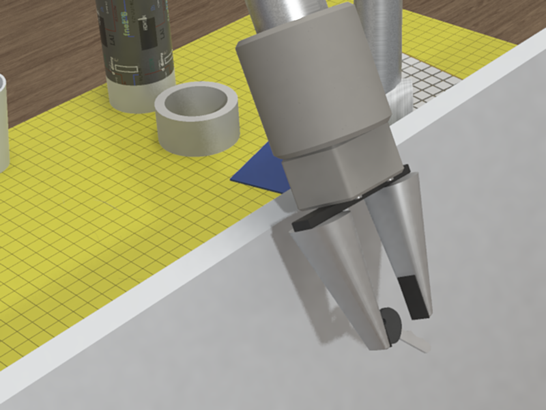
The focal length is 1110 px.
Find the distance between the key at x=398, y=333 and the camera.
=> About 66.8 cm from the camera.
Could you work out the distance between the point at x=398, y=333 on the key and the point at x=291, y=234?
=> About 9.6 cm apart.
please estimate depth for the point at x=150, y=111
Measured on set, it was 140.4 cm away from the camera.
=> From what you told me, 140.4 cm.
